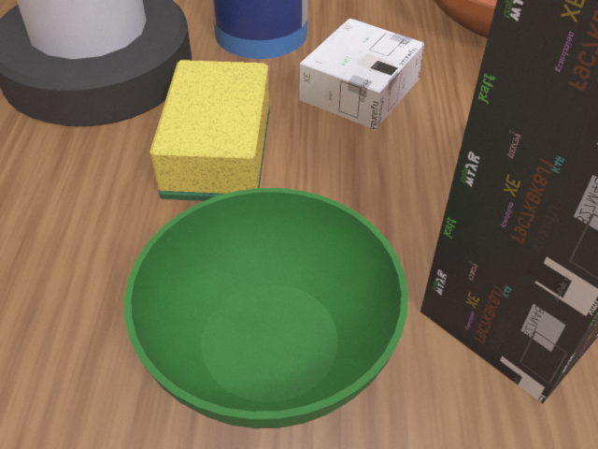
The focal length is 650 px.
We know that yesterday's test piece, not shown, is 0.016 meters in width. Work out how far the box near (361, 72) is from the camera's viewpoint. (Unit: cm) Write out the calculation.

True span ≈ 7.0 cm
Opposite edges: (312, 53), (409, 89)
Span in pixels = sqrt((409 - 312)^2 + (89 - 53)^2) = 103 px
Depth = focal length * true span / span in pixels = 650 * 7.0 / 103 = 44.2 cm
